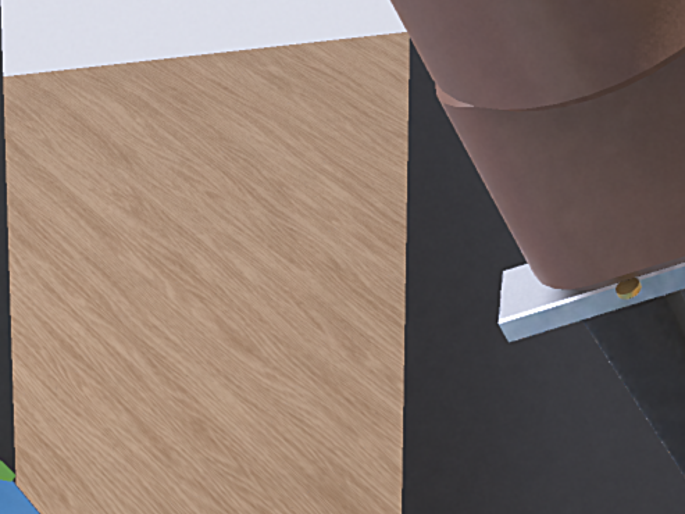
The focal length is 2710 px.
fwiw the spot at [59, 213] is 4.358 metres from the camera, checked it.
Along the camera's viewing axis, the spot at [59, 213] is 4.358 metres out.
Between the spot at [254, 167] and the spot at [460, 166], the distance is 3.021 metres.
